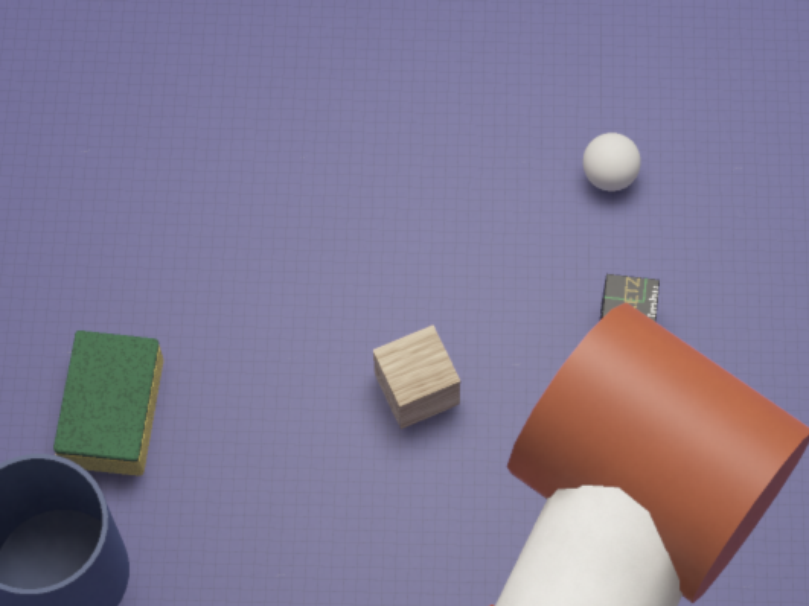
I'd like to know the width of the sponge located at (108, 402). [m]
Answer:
about 0.06 metres
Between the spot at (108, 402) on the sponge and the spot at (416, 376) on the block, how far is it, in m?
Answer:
about 0.2 metres
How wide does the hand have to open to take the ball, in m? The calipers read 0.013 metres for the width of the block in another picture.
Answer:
about 0.04 metres
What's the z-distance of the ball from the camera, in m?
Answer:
about 1.53 metres
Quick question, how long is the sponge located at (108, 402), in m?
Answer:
about 0.09 metres
